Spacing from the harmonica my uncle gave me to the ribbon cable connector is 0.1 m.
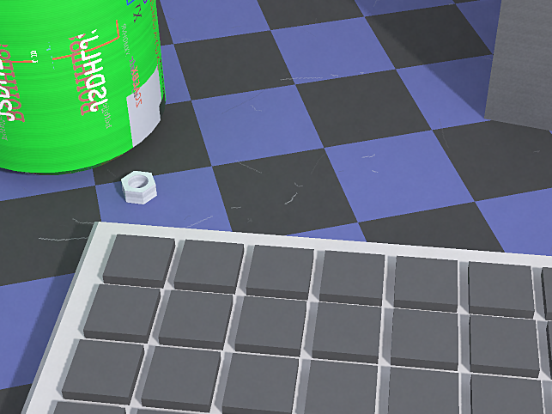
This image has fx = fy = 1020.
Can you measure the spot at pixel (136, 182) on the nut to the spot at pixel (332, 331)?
0.096 m.
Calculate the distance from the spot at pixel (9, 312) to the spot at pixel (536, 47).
0.179 m.
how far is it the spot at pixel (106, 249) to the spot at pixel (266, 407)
0.071 m.
